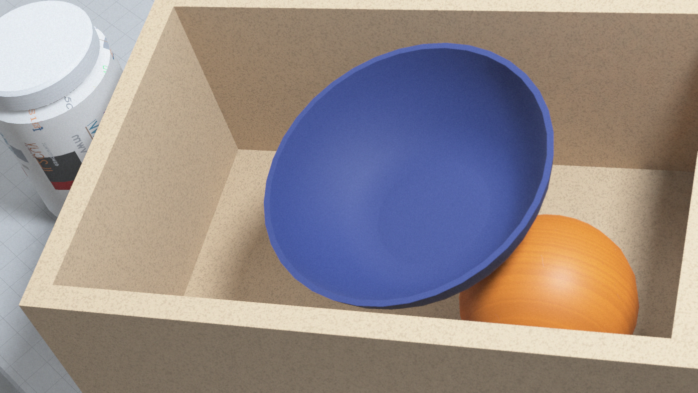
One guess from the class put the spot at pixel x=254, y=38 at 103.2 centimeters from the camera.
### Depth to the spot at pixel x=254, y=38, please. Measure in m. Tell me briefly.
Looks like 0.76 m.

